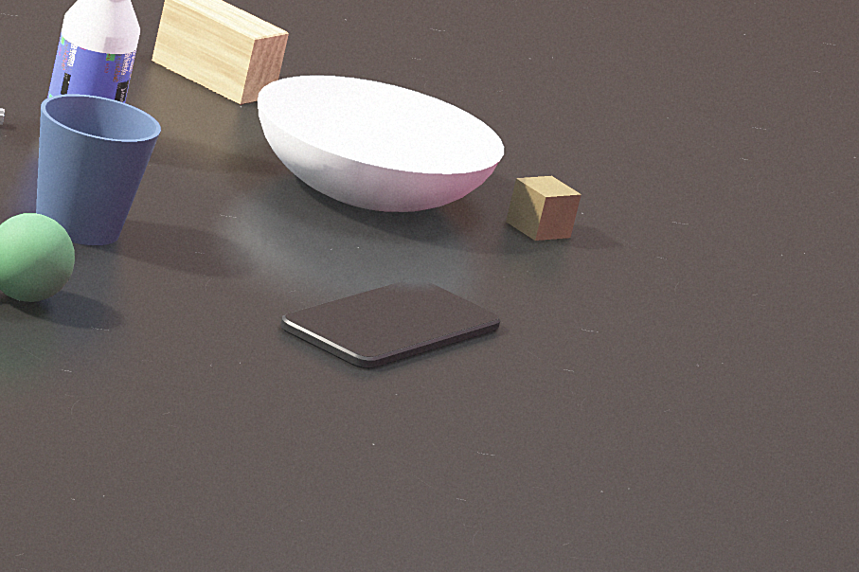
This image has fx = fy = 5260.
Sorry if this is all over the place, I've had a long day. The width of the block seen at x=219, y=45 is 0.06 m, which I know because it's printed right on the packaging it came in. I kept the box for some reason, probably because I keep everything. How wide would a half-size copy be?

0.03 m.

